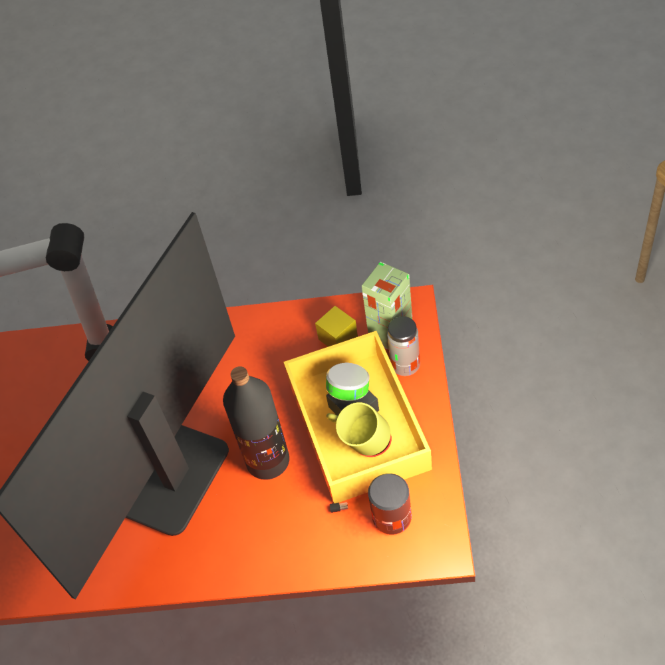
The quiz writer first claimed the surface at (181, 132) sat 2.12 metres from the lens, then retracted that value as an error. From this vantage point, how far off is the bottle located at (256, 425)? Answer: 1.8 metres
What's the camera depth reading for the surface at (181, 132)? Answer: 3.6 metres
